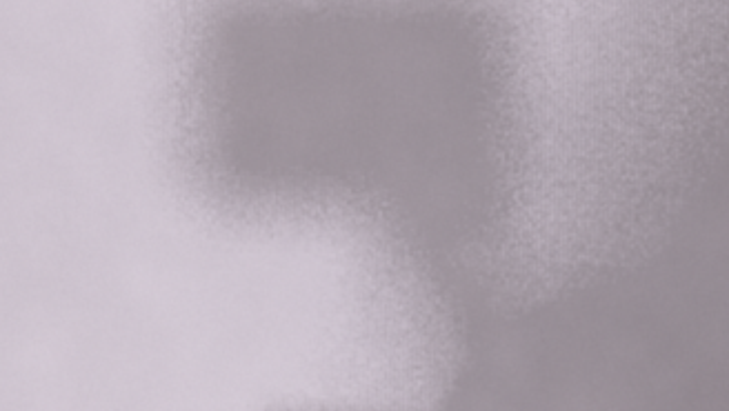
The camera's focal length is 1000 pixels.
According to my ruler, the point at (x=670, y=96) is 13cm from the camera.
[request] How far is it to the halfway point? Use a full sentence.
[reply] That comes to 6.5cm.
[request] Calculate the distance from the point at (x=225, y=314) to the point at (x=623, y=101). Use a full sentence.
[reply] Taking depth into account, the point at (x=225, y=314) and the point at (x=623, y=101) are 6.5cm apart.
